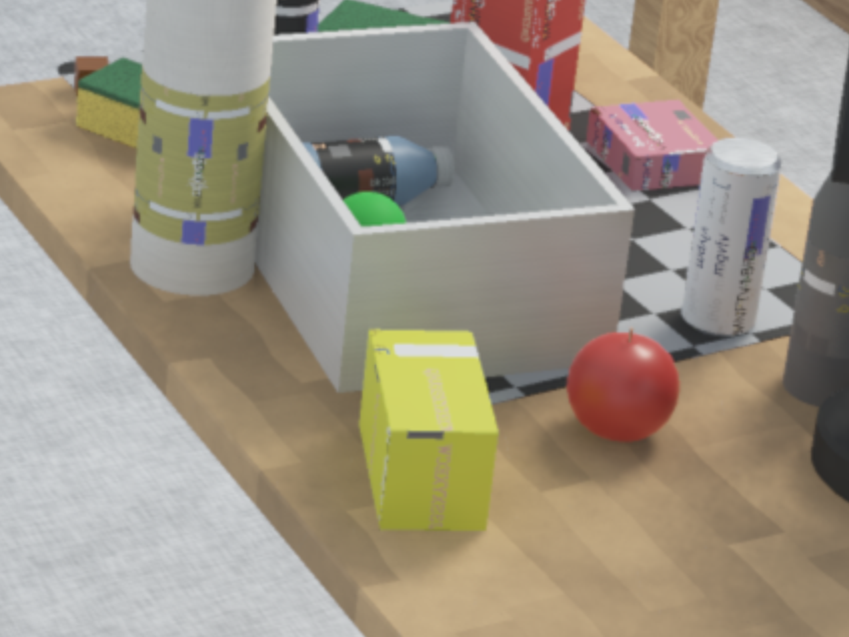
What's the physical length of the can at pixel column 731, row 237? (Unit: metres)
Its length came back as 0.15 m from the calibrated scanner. 0.15 m.
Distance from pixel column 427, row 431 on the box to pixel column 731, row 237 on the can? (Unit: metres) Approximately 0.37 m.
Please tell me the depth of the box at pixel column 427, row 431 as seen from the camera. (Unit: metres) Approximately 2.2 m.
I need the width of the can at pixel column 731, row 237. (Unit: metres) Approximately 0.06 m.
